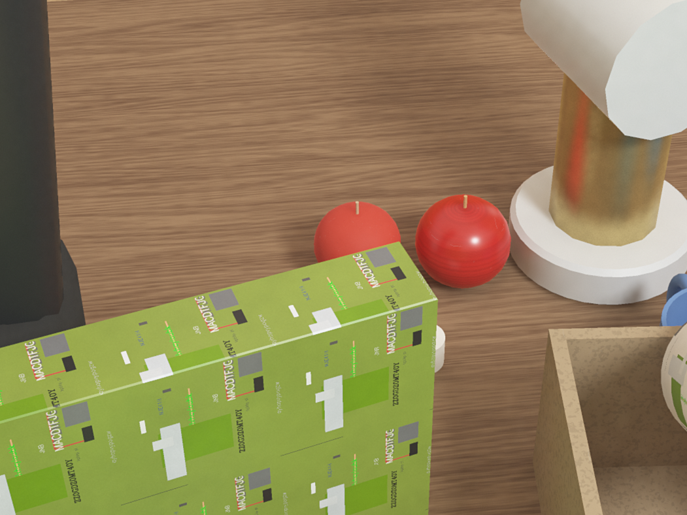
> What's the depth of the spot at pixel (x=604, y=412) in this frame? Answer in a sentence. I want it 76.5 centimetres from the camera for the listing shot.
The depth at the spot at pixel (x=604, y=412) is 83.3 centimetres.
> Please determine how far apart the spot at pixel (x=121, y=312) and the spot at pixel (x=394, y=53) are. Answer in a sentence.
A straight line from the spot at pixel (x=121, y=312) to the spot at pixel (x=394, y=53) would be 40.8 centimetres long.
